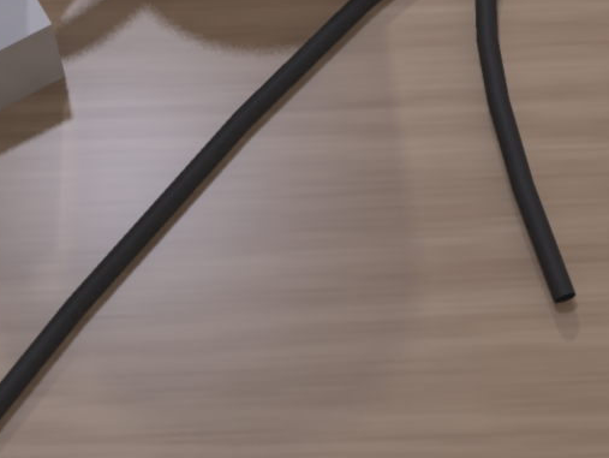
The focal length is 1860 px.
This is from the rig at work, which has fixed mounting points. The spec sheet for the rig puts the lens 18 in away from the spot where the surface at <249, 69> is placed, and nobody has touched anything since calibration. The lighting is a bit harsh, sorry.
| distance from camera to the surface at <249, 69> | 18 in |
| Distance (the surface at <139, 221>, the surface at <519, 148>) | 3.6 in |
